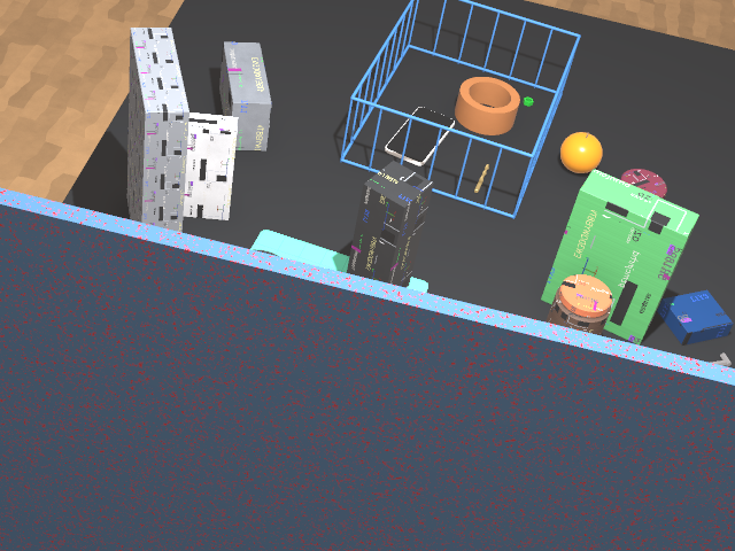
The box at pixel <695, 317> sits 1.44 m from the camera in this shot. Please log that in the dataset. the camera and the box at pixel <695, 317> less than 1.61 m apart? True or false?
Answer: true
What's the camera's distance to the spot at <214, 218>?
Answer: 1.47 m
